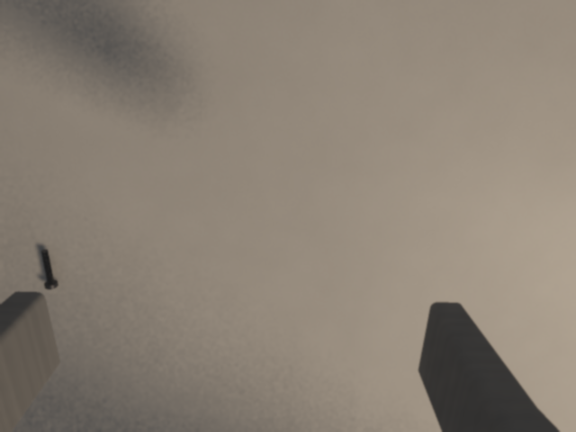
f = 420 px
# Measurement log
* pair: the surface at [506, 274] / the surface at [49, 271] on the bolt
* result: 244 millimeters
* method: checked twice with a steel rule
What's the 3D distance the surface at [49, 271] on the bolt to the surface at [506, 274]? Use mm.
244 millimeters
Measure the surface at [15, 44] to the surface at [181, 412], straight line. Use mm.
221 millimeters
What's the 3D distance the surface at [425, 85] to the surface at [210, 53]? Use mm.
98 millimeters
